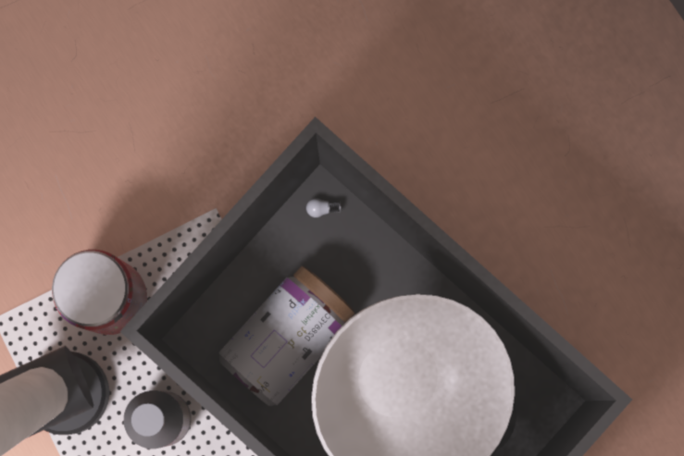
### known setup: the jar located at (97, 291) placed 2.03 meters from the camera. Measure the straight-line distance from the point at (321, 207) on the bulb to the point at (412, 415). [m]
0.31 meters

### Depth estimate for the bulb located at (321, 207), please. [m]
2.19 meters

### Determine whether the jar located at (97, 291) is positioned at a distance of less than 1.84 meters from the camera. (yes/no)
no

